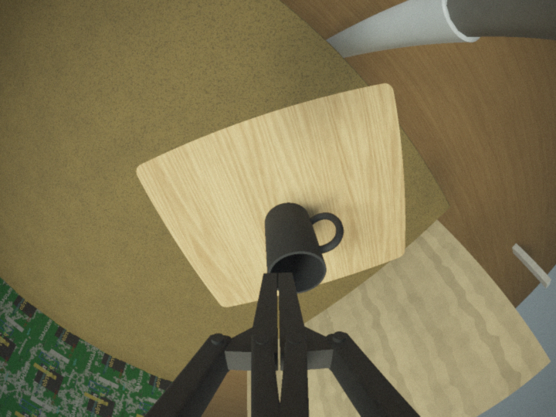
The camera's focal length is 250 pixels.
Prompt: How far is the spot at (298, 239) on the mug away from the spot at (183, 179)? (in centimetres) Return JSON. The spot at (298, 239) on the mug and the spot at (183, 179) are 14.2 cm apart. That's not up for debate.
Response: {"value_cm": 14.2}

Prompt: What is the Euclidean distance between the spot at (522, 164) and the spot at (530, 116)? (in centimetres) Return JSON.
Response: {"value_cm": 29.3}

